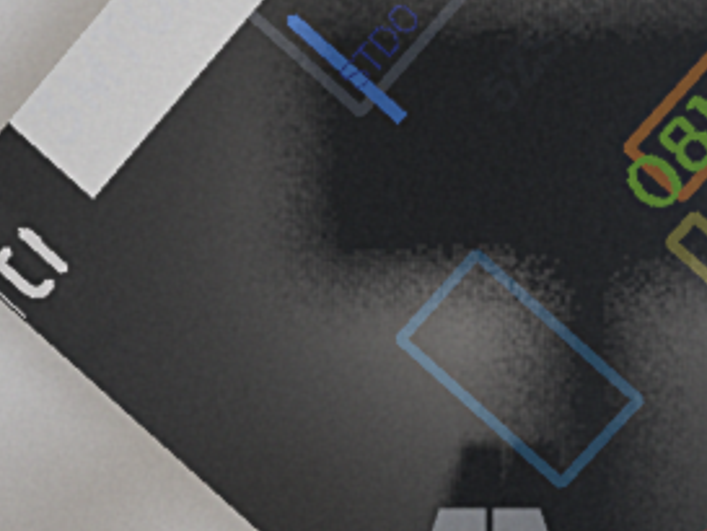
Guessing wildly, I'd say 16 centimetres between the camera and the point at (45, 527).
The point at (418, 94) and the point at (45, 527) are 8.6 centimetres apart.
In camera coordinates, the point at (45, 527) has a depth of 17 centimetres.
